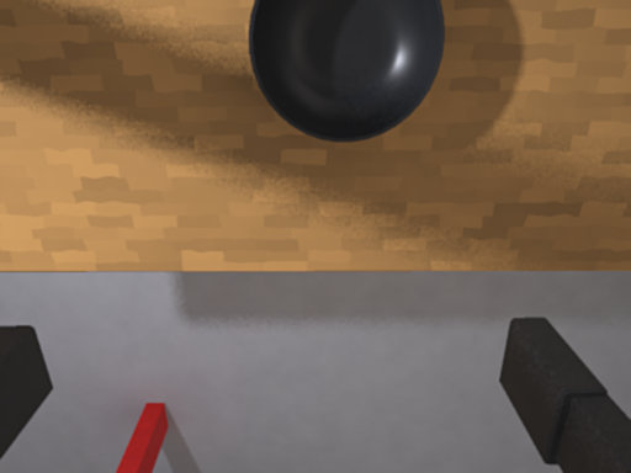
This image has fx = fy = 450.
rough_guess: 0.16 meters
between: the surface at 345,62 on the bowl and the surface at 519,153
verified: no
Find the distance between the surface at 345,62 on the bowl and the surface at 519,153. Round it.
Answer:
0.17 meters
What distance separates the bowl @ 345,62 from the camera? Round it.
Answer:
0.35 meters
